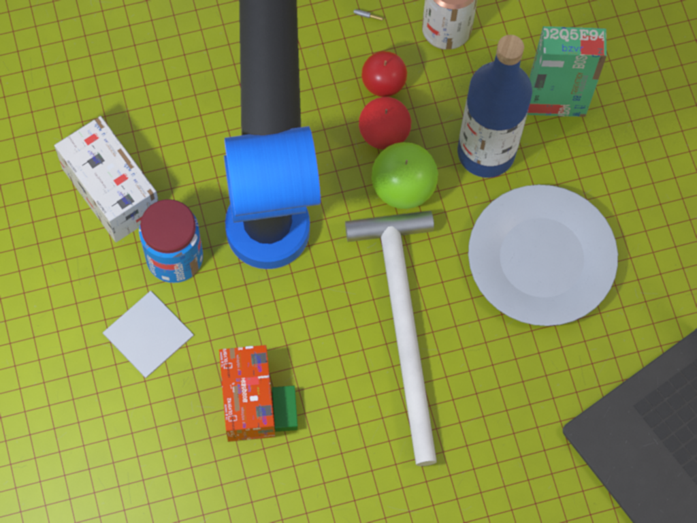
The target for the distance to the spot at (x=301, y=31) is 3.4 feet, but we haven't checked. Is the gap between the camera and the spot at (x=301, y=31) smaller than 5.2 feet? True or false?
false

